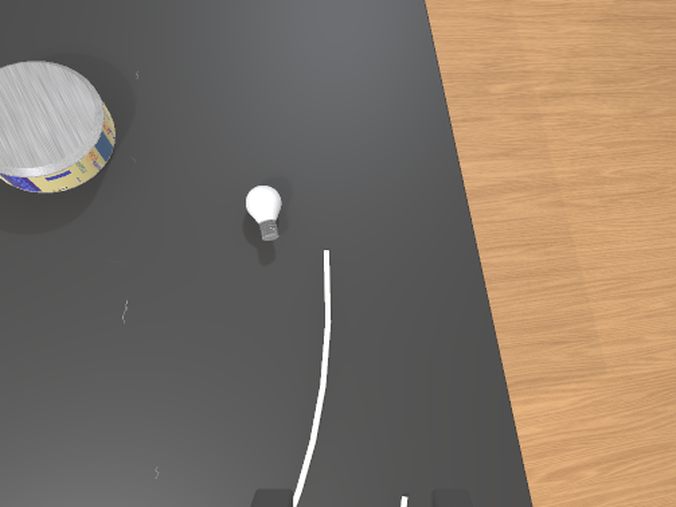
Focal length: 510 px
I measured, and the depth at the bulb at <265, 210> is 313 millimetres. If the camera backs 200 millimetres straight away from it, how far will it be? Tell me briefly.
It works out to 513 millimetres.
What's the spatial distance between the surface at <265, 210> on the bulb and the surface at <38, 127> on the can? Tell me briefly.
Straight line: 132 millimetres.
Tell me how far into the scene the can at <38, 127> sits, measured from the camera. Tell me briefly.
That's 299 millimetres.
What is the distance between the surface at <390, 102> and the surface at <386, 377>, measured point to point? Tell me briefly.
Straight line: 191 millimetres.
